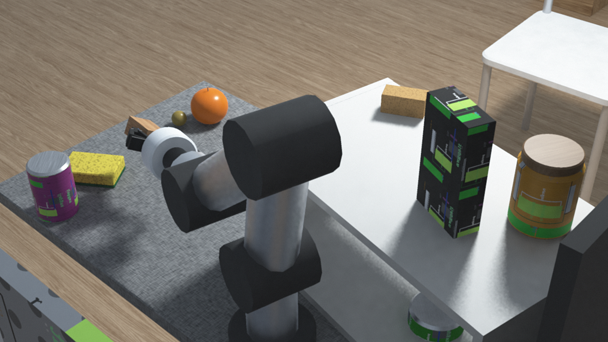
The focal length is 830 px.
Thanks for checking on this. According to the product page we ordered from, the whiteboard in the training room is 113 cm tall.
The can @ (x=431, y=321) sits 120.5 cm from the camera.
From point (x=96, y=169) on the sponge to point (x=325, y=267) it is 48.9 cm.
